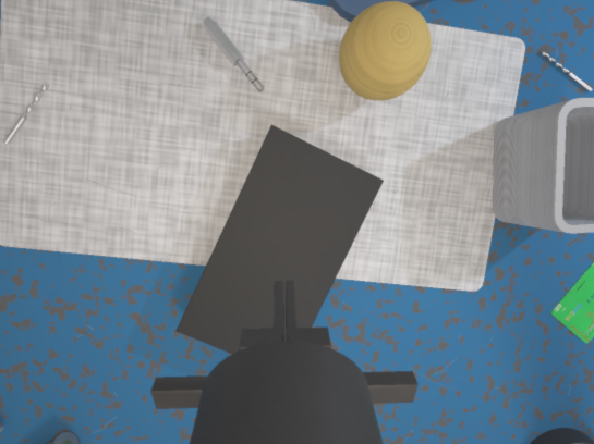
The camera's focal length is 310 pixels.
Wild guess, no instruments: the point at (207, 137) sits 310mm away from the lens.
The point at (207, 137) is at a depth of 259mm.
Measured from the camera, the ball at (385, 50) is 201mm away.
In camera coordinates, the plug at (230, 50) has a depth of 241mm.
